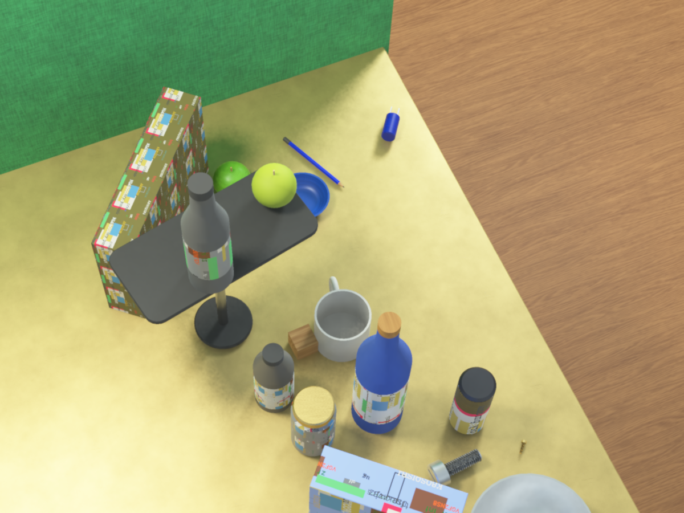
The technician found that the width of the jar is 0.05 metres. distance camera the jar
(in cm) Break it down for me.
Physical size ≈ 5.0 cm (given)
Edges: (290, 420), (335, 420)
Size in the image = 335 − 290 = 45 px
Focal length ≈ 1330 px
Depth = focal length × physical size ÷ size in the image = 1330 × 5.0 ÷ 45 = 147.8 cm
